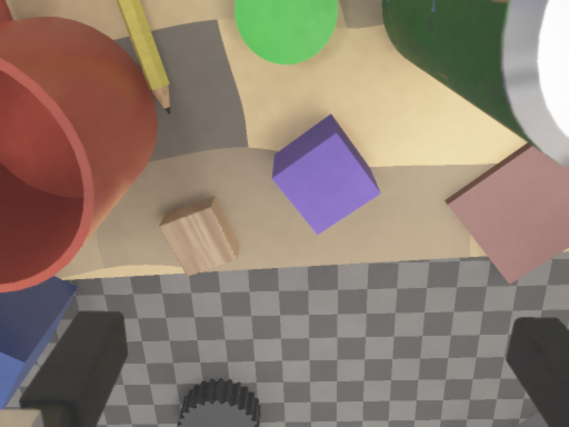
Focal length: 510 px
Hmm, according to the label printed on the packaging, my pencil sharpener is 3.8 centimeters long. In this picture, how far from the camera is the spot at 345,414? 29.3 centimeters
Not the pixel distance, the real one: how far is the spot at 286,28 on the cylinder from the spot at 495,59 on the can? 11.1 centimeters
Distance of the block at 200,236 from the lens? 23 centimeters
